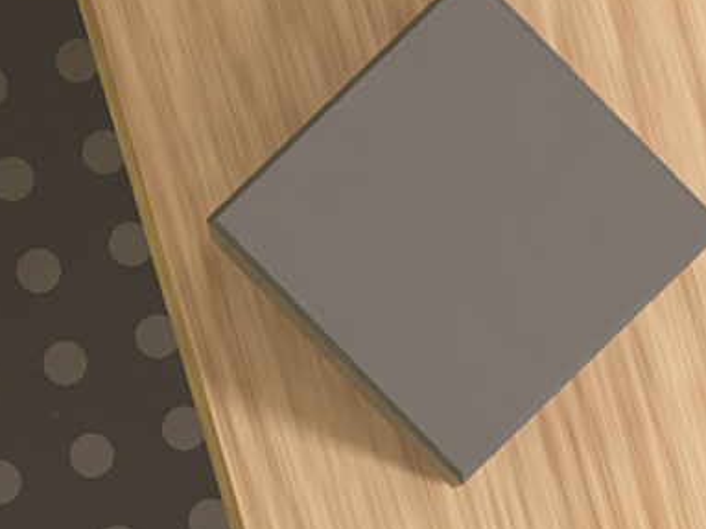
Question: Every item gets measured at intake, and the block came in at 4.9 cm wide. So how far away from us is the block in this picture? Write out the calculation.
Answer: Physical size = 4.9 cm, as given
Opposite edges: (326, 359), (598, 96)
Apparent size = √((598 - 326)² + (359 - 96)²) = 378 px
Focal length ≈ 5220 px
Depth = focal length × physical size / apparent size = 5220 × 4.9 / 378 = 67.7 cm
